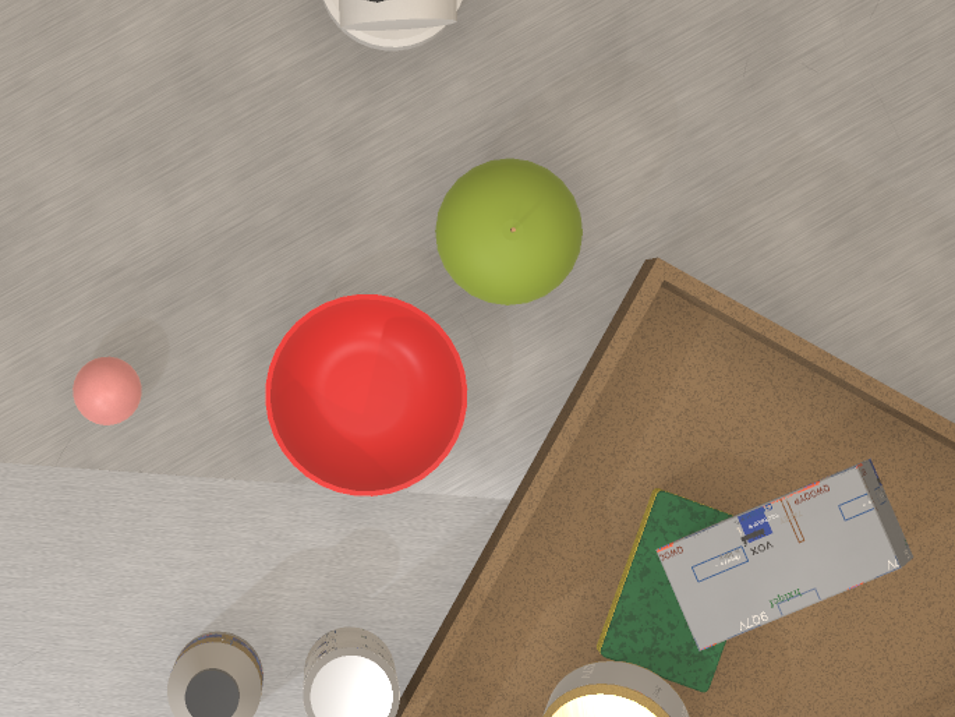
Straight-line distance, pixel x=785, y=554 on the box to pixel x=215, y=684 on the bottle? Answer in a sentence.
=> They're about 1.1 feet apart.
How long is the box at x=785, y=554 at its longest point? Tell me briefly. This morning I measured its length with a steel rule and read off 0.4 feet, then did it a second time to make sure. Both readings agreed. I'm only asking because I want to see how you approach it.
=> According to the information above, 0.4 feet.
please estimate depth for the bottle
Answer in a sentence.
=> The depth is 5.8 feet.
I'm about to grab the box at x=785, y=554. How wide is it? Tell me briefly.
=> 0.2 feet
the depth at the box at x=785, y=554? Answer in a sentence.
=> It's 5.8 feet away.
